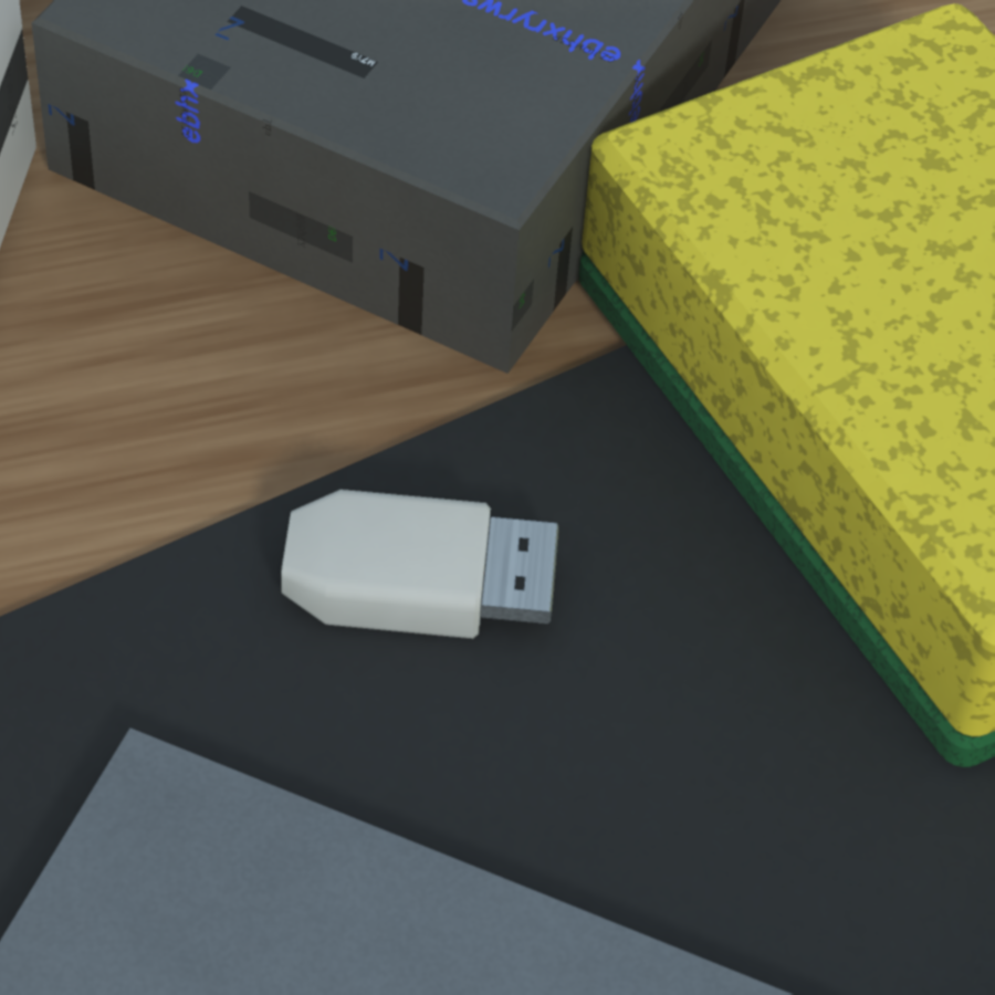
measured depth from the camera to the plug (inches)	13.8
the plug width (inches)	0.7
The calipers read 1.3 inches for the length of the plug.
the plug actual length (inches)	1.3
